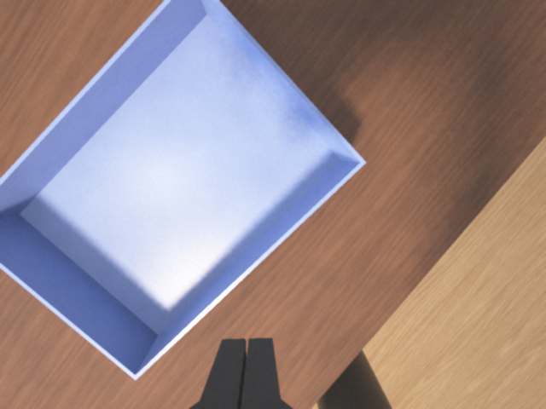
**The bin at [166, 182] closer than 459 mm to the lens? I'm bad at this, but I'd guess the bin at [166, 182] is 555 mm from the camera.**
Yep.

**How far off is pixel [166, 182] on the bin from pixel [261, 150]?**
From pixel [166, 182] on the bin to pixel [261, 150] it is 89 mm.

